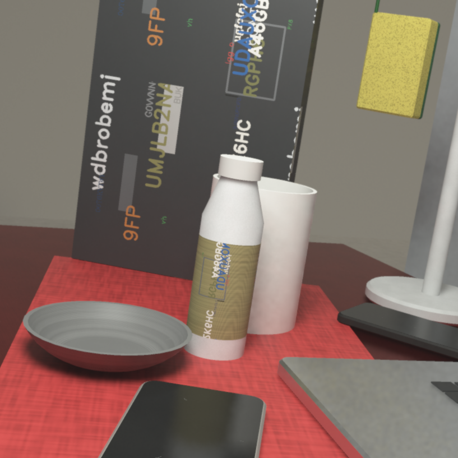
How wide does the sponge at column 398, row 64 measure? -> Roughly 6.9 cm
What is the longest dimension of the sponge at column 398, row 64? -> Roughly 9.8 cm
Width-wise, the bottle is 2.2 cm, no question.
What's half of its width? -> 1.1 cm
